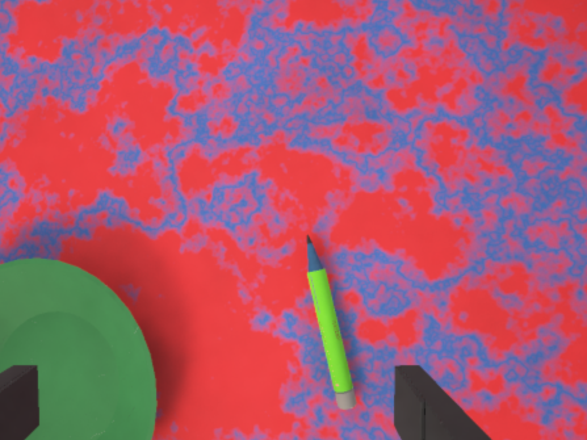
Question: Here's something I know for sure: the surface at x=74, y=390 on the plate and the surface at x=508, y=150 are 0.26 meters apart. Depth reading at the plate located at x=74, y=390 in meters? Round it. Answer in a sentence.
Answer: The plate located at x=74, y=390 sits 0.22 meters from the camera.

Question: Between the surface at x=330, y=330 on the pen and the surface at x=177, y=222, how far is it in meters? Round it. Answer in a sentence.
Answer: Going straight from the surface at x=330, y=330 on the pen to the surface at x=177, y=222 covers 0.1 meters.

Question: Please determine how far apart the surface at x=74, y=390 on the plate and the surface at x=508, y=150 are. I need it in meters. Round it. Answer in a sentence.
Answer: The straight-line distance between the surface at x=74, y=390 on the plate and the surface at x=508, y=150 is 0.26 meters.

